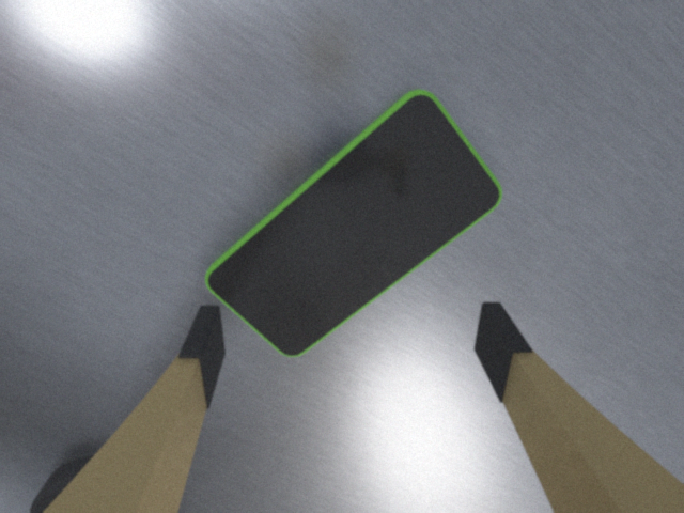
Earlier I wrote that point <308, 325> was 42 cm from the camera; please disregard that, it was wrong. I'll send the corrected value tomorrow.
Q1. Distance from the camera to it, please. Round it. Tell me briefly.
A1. Close to 26 cm.

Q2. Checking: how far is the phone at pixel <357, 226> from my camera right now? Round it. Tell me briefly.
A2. Roughly 23 cm.

